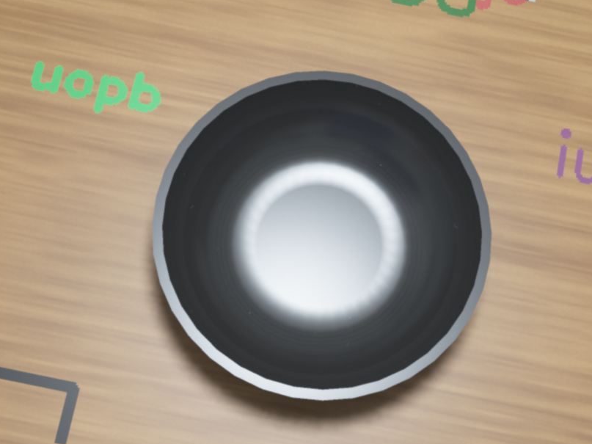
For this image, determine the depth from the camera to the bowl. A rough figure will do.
16in
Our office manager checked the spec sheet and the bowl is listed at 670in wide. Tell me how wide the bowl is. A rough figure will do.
That 670in doesn't fit this picture. I'd estimate 4in.
